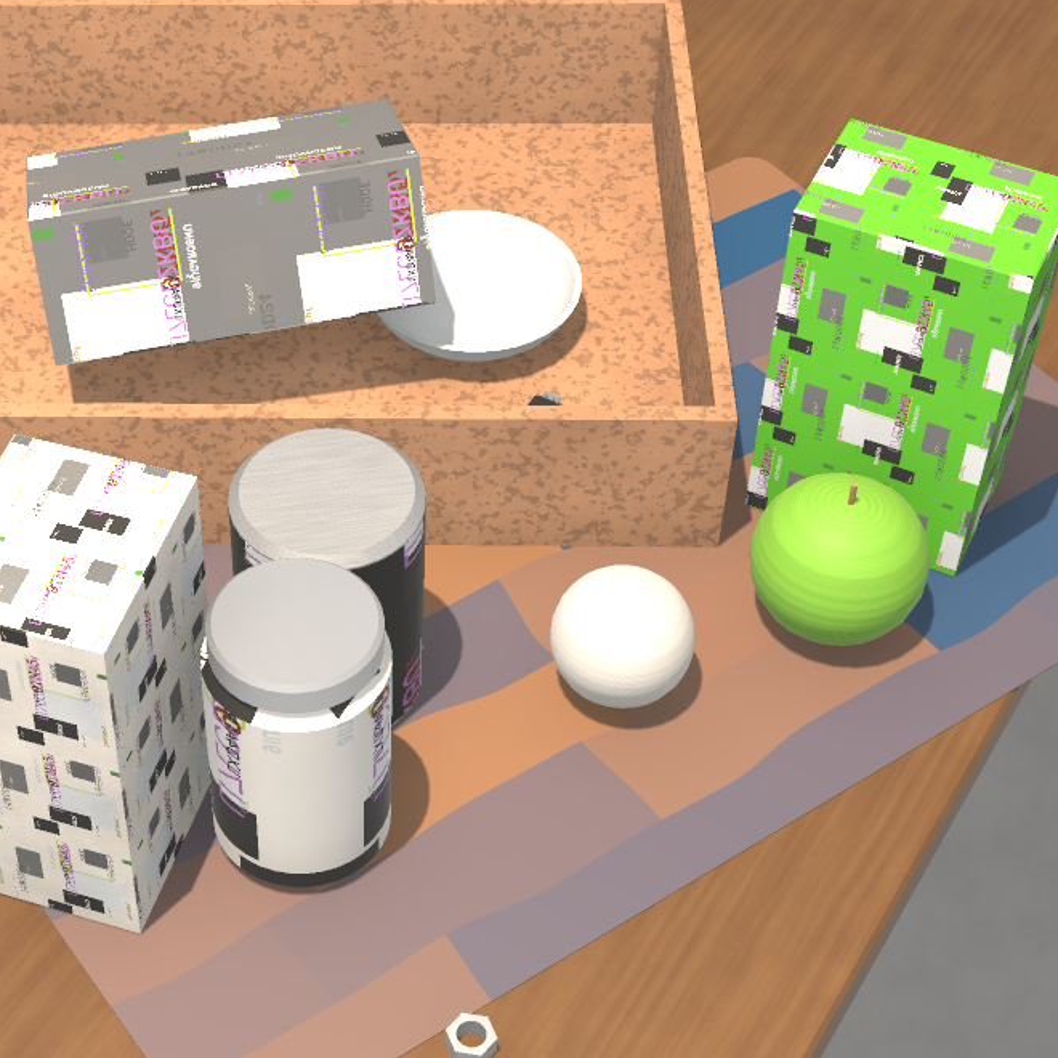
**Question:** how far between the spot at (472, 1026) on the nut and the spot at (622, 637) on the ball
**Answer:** about 0.163 m

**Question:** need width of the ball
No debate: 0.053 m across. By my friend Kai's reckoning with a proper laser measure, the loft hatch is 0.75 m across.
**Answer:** 0.053 m

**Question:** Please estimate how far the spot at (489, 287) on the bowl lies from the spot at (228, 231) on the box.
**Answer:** about 0.16 m

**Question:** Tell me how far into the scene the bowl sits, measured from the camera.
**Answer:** about 1.075 m

